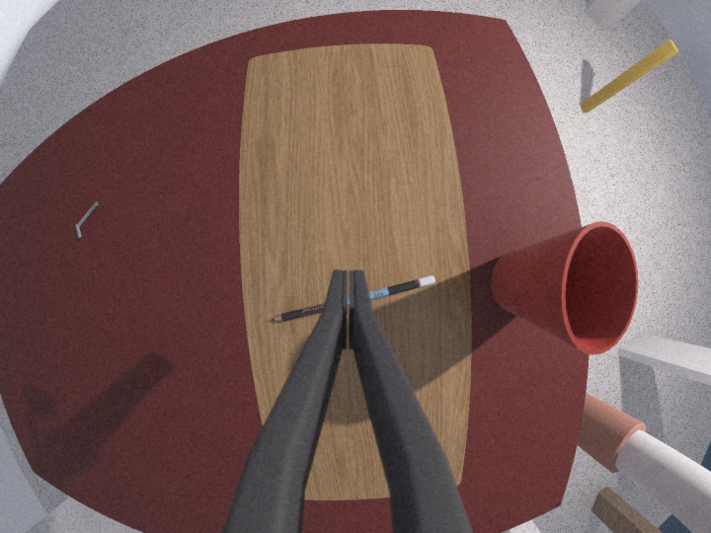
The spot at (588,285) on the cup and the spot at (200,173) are 0.356 metres apart.
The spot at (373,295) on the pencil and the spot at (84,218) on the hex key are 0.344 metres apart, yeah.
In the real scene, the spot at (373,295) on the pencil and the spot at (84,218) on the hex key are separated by 0.344 metres, point to point.
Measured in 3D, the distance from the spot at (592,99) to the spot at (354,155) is 1.485 metres.
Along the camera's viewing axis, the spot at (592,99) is 0.855 metres out.
